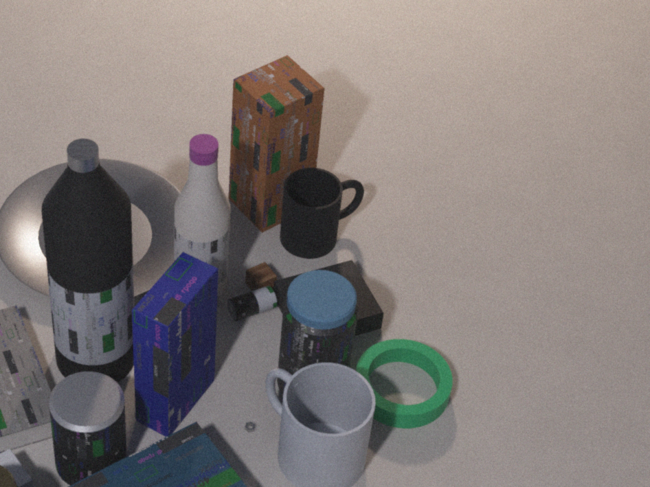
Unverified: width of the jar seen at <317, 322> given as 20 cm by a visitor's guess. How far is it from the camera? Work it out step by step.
Real span ≈ 7.3 cm
Edges: (282, 320), (355, 326)
Apparent span = √((355 − 282)² + (326 − 320)²) = 73 px
Focal length ≈ 1440 px
Distance = focal length × real span ÷ apparent span = 1440 × 7.3 ÷ 73 = 144.0 cm
